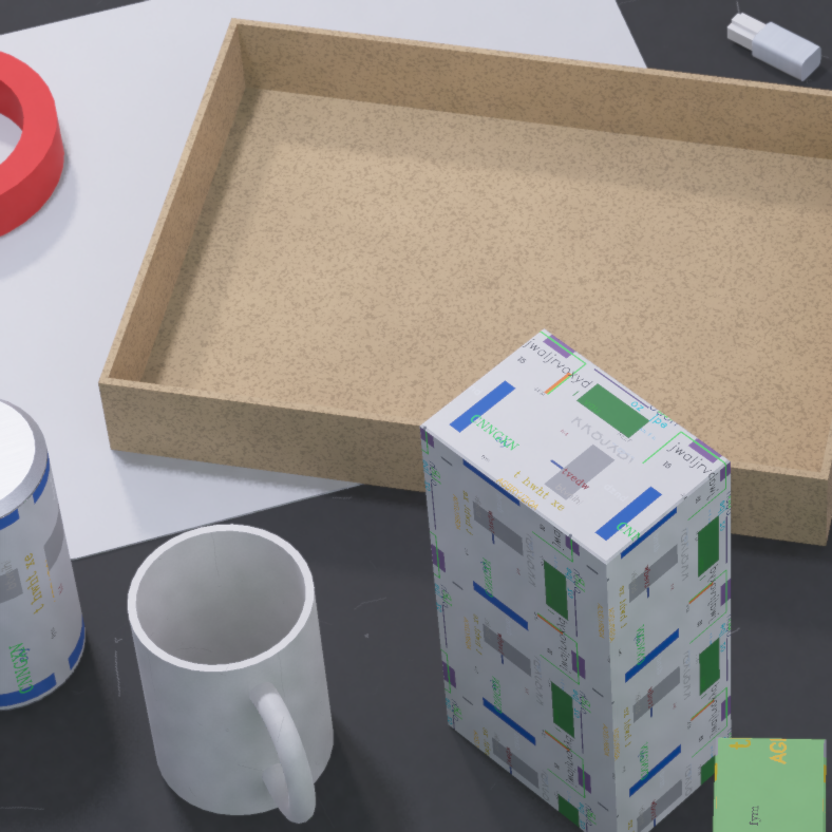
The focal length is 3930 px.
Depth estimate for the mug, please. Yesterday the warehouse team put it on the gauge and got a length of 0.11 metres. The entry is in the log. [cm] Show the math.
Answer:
True span = 11.0 cm (from the question)
Opposite edges: (211, 526), (249, 813)
Span in the image = sqrt((249 - 211)**2 + (813 - 526)**2) = 290 px
Depth = focal length * true span / span in the image = 3930 * 11.0 / 290 = 149.1 cm
